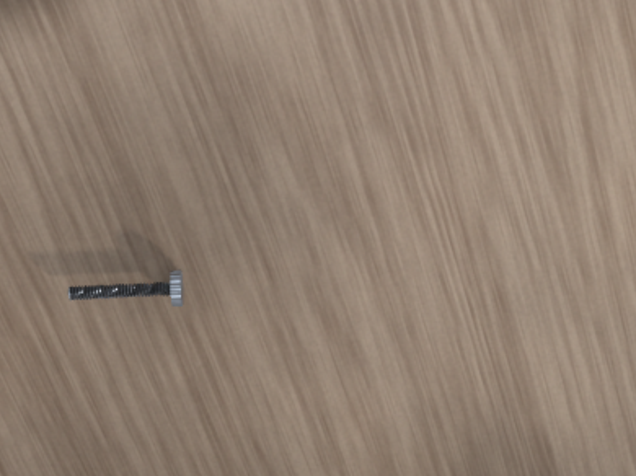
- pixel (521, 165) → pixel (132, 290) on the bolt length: 8 cm
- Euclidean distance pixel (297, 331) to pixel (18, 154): 6.6 cm
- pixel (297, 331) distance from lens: 18 cm
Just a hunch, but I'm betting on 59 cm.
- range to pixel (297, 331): 18 cm
